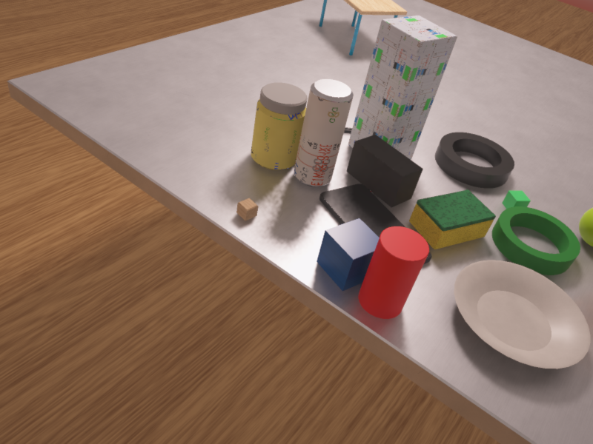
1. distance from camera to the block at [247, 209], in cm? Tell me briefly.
Depth: 60.9 centimetres.
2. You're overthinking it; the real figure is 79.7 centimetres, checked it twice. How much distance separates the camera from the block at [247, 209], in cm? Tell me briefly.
The stated value is 79.7 centimetres.
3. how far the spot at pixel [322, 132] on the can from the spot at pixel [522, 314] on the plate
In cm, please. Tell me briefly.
It comes to 40.6 centimetres.
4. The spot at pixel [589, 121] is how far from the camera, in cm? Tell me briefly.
130.9 centimetres from the camera.
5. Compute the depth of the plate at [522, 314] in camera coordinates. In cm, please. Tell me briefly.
75.1 centimetres from the camera.
